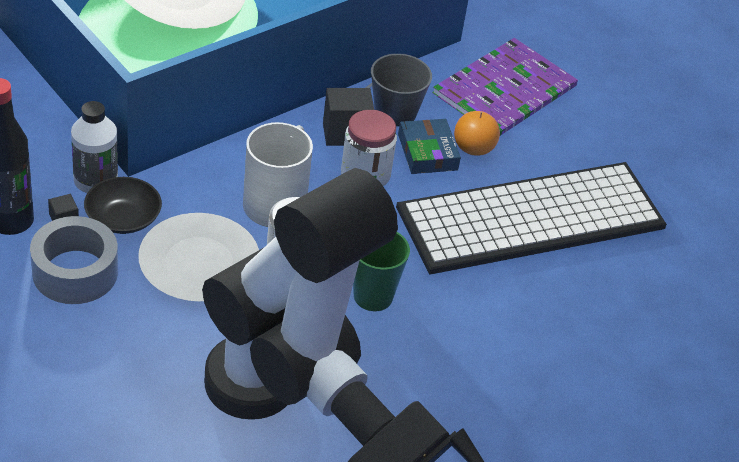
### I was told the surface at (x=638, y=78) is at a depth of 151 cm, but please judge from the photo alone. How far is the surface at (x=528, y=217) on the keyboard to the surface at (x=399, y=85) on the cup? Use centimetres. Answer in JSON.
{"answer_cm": 31}

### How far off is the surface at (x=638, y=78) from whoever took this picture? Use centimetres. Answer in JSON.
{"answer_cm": 233}

